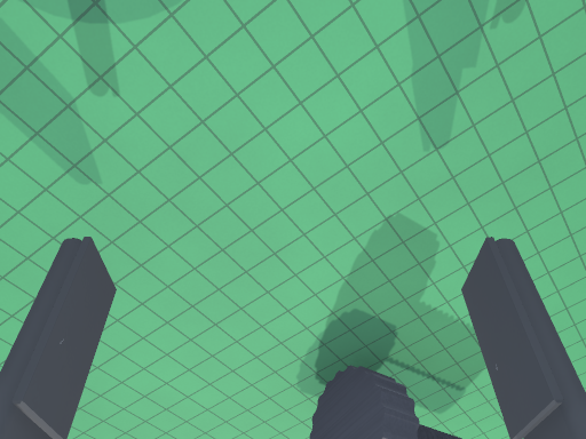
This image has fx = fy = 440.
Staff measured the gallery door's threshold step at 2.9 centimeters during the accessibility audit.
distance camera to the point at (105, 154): 13.2 centimeters.
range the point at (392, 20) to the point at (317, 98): 2.9 centimeters.
